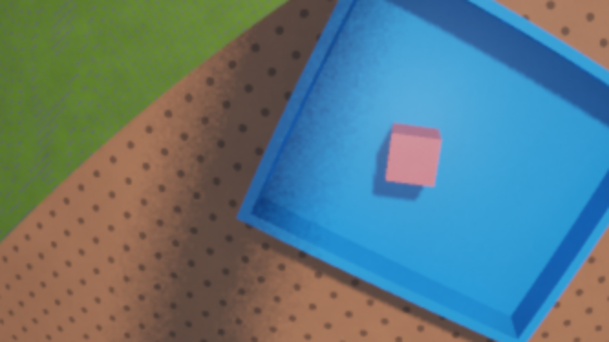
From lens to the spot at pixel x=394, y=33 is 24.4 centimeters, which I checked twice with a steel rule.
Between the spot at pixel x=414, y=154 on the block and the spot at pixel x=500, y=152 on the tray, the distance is 4.5 centimeters.
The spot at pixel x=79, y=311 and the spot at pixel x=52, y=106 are 86 centimeters apart.
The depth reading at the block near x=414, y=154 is 23.7 centimeters.
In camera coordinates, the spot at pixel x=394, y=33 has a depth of 24.4 centimeters.
